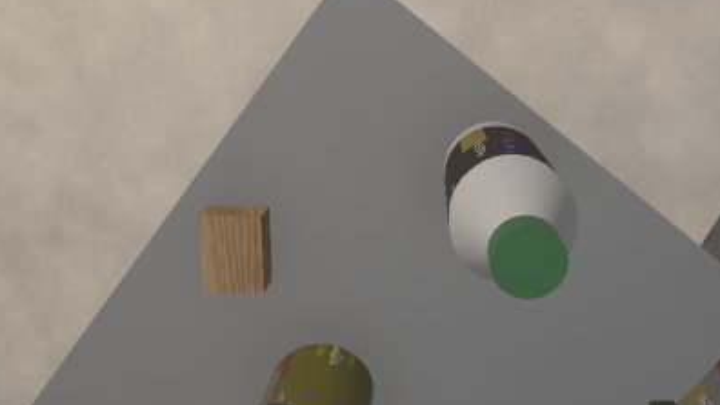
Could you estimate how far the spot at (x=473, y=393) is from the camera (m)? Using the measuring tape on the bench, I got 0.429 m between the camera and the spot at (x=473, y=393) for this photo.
0.429 m
